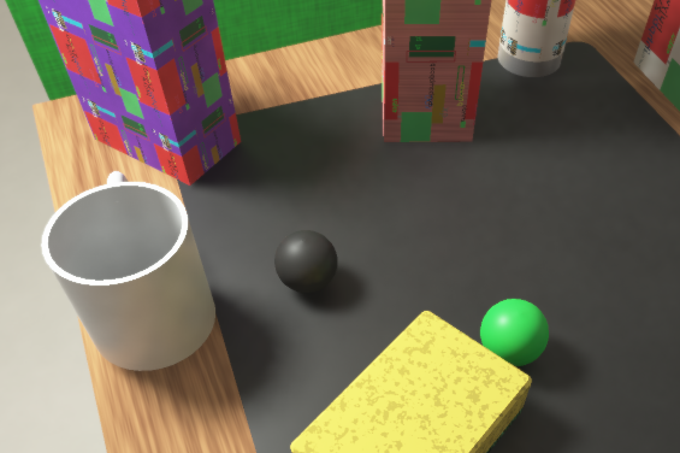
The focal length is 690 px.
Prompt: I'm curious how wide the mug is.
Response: about 7.4 centimetres

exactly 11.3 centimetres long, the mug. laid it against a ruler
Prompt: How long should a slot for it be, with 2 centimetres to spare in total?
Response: 13.3 centimetres

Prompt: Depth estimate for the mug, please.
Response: about 44.5 centimetres

